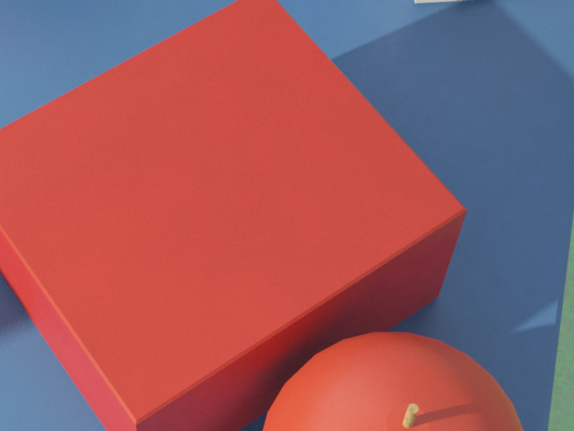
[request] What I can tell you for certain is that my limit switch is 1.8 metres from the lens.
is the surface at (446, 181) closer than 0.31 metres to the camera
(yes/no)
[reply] No
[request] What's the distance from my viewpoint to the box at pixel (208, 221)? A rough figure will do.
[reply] It's about 0.34 metres away.
